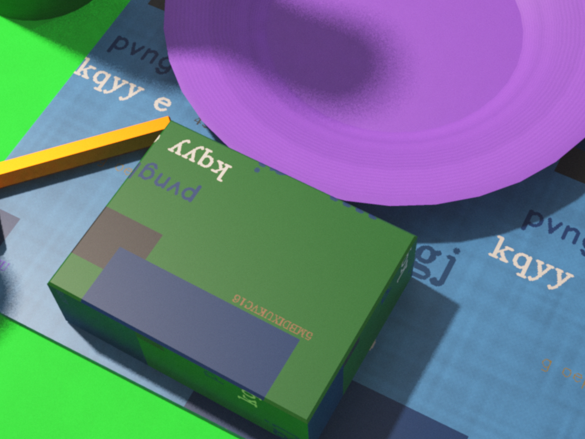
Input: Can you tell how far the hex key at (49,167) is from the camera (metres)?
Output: 0.366 m.
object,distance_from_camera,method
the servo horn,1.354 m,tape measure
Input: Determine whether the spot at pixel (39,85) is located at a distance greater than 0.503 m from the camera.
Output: No.
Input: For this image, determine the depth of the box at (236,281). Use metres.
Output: 0.318 m.
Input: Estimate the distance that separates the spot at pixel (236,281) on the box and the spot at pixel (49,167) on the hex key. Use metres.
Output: 0.089 m.
